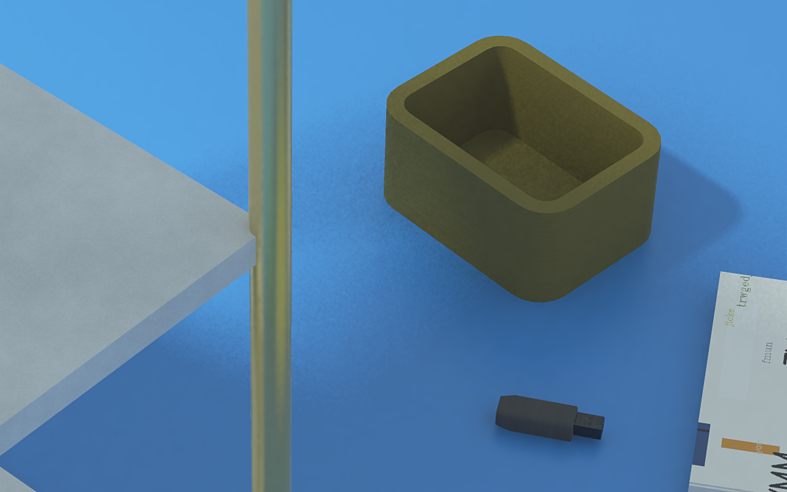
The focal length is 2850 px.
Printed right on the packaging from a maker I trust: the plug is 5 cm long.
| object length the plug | 5 cm |
